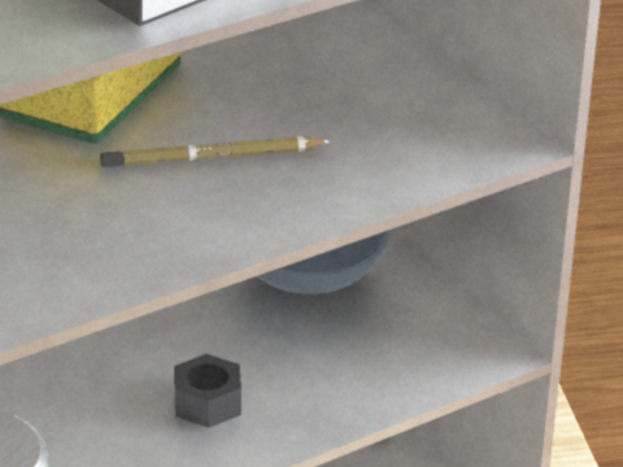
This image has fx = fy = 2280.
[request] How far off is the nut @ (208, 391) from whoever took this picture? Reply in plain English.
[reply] I'd say 1314 millimeters.
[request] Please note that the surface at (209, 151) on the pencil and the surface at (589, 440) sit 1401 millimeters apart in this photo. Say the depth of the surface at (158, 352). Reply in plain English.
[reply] Depth: 1277 millimeters.
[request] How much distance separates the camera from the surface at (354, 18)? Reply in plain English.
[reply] The camera is 1313 millimeters from the surface at (354, 18).
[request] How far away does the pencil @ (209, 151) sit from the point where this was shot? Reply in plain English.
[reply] The depth is 1182 millimeters.
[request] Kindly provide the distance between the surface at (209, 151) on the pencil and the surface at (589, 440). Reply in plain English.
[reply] I'll go with the given 1401 millimeters.
